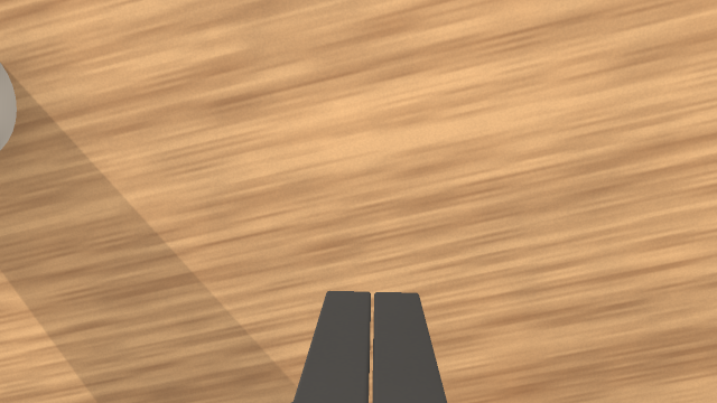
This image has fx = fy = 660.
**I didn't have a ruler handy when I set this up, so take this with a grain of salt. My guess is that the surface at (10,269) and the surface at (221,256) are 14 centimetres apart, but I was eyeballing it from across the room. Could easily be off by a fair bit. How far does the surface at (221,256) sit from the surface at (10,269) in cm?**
8.4

